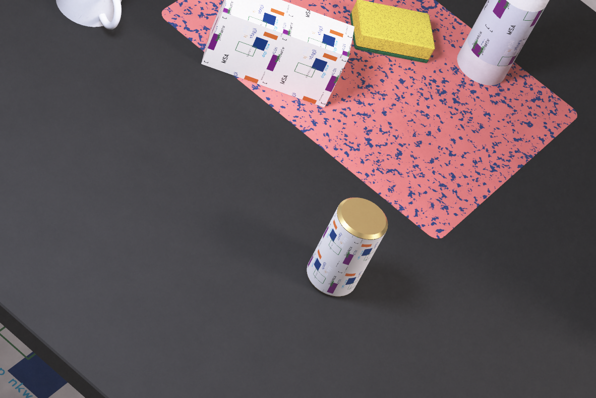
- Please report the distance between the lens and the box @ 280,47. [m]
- 2.55 m
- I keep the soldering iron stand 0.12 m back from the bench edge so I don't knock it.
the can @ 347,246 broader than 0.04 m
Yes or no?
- Yes
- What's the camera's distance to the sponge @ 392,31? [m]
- 2.73 m
